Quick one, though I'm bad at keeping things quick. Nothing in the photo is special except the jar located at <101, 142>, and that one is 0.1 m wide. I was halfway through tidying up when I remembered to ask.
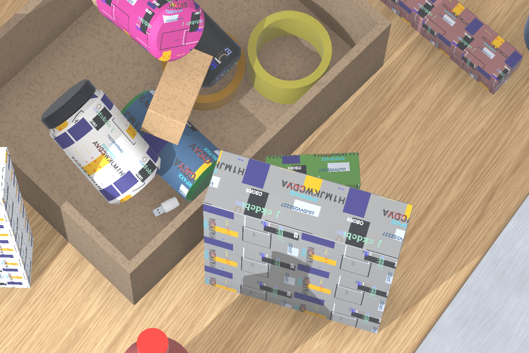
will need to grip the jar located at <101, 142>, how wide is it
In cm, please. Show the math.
Actual size = 10.0 cm (from the question)
No estimate is needed, so the answer is 10.0 cm.
